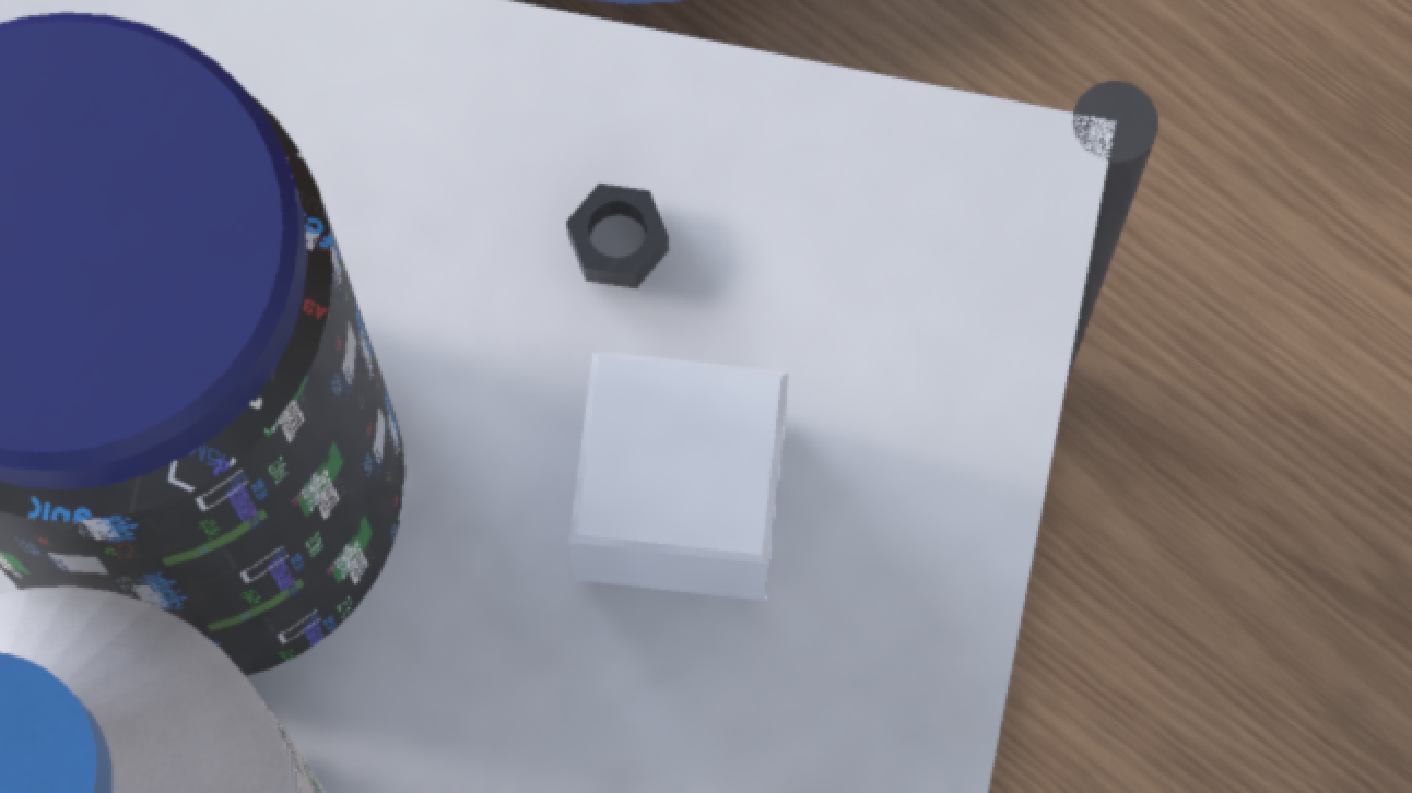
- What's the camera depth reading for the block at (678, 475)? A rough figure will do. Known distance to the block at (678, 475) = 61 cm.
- 61 cm.
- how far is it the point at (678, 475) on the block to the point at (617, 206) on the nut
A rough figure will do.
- 6 cm.
